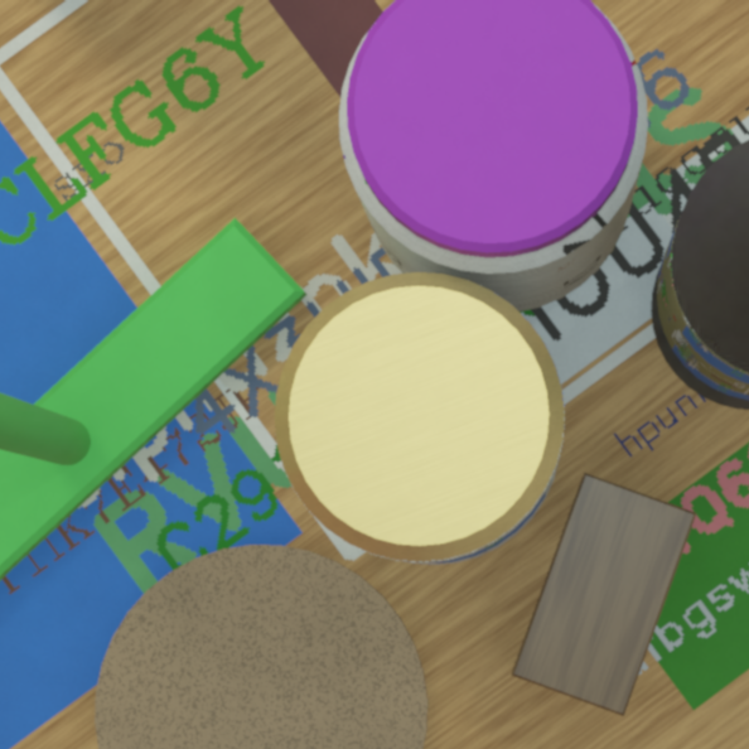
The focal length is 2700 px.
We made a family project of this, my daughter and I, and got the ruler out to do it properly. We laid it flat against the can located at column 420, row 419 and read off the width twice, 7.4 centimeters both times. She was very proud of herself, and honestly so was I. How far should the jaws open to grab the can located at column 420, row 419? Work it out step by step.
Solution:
Actual size: about 7.4 cm (your figure)
Answer: 7.4 cm
